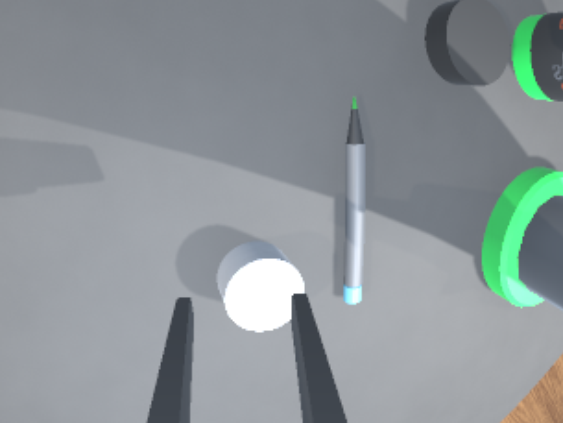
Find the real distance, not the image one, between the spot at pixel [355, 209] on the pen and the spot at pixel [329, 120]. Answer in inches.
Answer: 1.7
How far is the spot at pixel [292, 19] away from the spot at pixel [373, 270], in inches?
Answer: 5.3
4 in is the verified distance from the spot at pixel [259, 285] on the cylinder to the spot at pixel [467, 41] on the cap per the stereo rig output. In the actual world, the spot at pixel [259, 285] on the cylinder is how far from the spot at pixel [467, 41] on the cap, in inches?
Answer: 4
